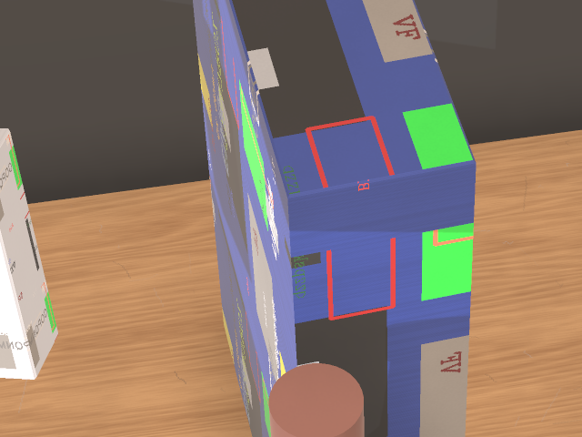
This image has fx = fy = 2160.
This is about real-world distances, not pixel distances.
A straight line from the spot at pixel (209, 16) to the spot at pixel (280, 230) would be 129 millimeters long.
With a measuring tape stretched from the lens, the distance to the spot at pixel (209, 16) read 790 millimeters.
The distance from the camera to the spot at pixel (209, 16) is 790 millimeters.
